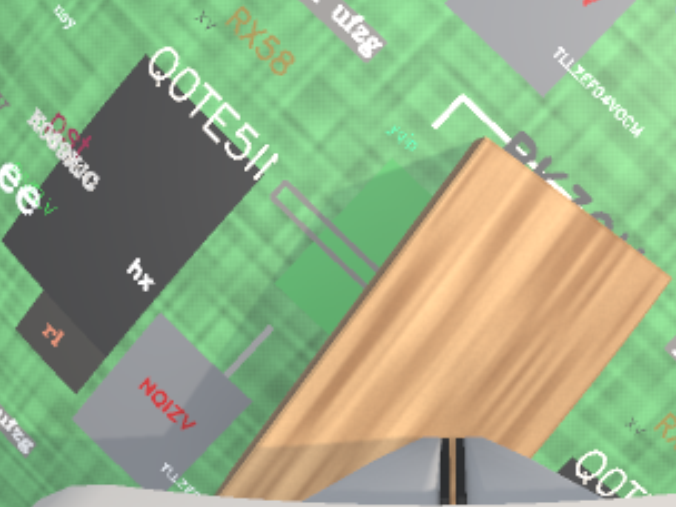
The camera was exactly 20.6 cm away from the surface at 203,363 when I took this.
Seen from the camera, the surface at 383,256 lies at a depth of 19.4 cm.
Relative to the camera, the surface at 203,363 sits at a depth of 20.6 cm.
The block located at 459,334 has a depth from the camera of 14.2 cm.
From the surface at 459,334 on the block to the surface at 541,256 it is 2.3 cm.
